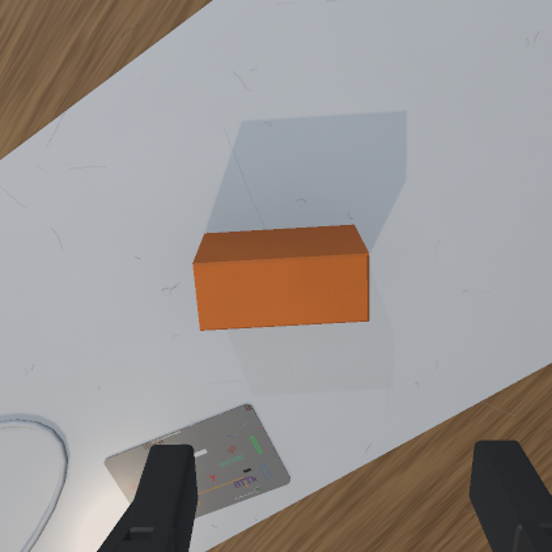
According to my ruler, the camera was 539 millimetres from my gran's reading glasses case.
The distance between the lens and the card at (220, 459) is 302 millimetres.
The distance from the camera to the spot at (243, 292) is 222 millimetres.
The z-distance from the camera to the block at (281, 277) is 220 millimetres.
